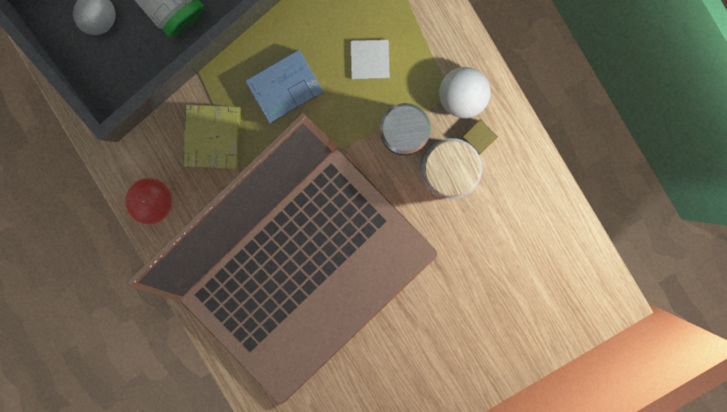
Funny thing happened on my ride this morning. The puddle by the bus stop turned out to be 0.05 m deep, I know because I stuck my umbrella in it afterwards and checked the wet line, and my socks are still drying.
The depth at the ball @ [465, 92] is 1.75 m.
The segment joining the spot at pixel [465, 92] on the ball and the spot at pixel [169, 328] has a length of 1.1 m.
